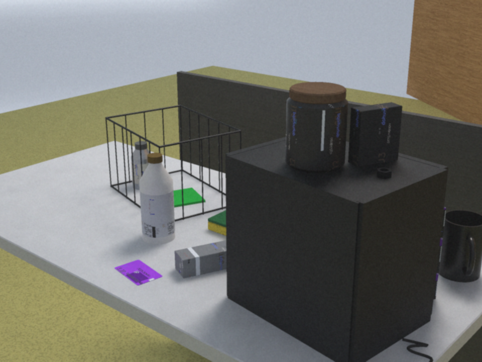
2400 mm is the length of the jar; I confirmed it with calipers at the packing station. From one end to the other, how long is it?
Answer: About 134 mm, going by the photo. Is 2400 mm a typo?
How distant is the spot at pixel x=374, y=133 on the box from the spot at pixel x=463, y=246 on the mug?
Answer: About 320 mm.
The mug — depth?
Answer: About 1180 mm.
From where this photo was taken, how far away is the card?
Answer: About 1249 mm.
